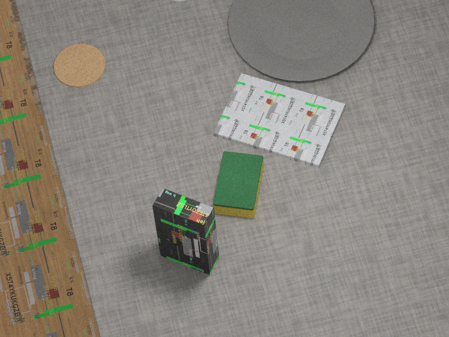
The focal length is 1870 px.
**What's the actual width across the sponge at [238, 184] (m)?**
0.07 m

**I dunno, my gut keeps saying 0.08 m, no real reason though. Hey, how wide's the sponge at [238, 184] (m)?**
0.07 m

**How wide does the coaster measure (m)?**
0.09 m

